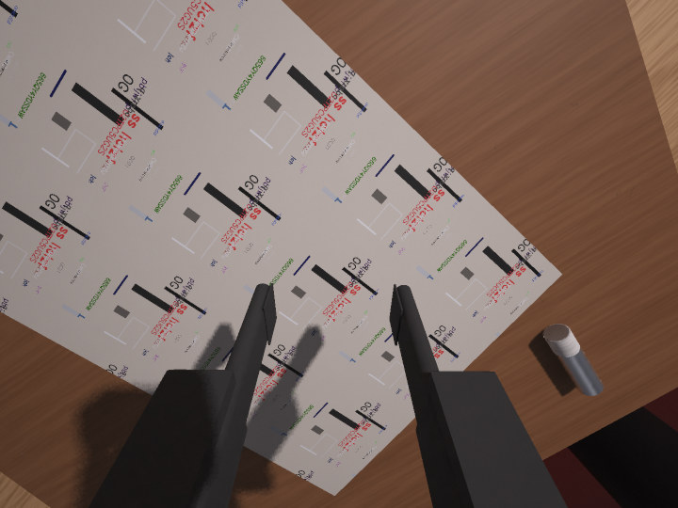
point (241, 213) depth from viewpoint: 0.156 meters
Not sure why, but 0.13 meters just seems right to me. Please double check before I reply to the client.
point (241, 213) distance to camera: 0.156 meters
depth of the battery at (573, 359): 0.179 meters
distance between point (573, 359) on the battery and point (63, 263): 0.286 meters
